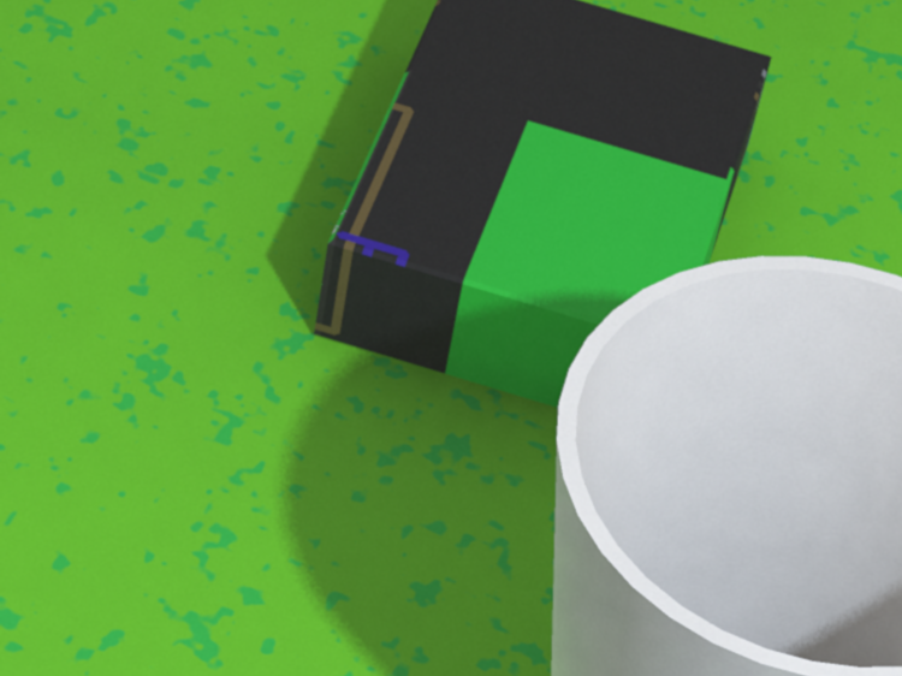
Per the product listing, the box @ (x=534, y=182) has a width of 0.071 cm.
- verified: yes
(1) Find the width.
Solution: Roughly 0.071 m. The 0.071 cm figure must have the wrong number or unit.
